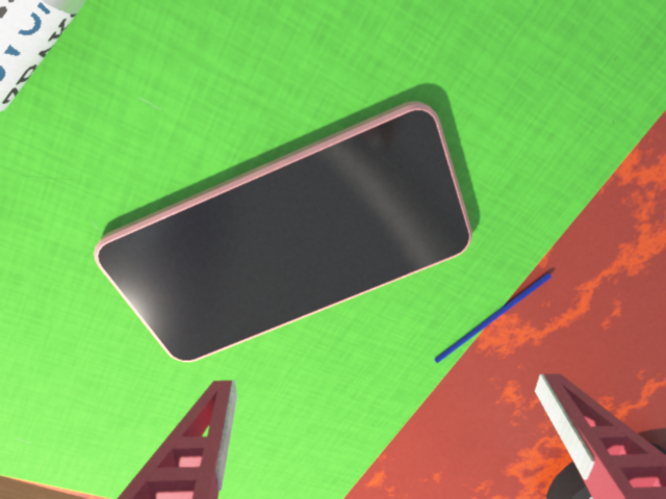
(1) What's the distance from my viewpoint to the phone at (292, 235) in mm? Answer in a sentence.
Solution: It's 209 millimeters away.
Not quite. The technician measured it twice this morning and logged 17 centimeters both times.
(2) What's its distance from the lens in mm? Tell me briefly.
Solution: 170 millimeters, as you mentioned.
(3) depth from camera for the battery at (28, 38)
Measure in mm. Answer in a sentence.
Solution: The camera is 119 millimeters from the battery at (28, 38).
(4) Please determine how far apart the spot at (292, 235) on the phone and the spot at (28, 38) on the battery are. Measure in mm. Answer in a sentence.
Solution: I get 92 millimeters.
